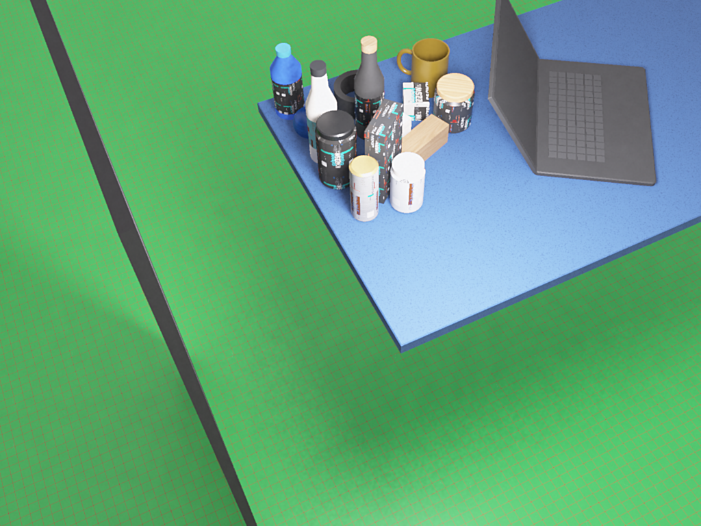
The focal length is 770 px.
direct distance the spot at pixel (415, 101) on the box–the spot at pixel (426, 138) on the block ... 0.11 m
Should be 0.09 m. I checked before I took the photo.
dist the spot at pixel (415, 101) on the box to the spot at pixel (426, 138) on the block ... 0.09 m
